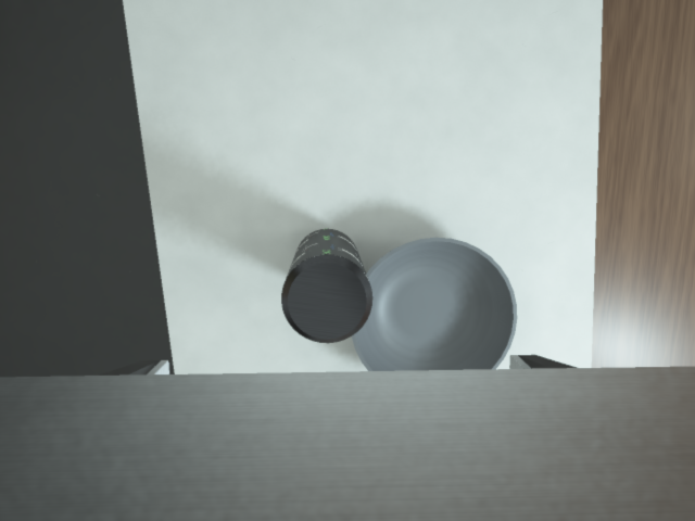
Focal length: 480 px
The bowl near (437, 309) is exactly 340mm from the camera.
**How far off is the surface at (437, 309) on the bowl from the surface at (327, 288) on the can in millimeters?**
138mm

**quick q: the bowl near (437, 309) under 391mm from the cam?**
yes

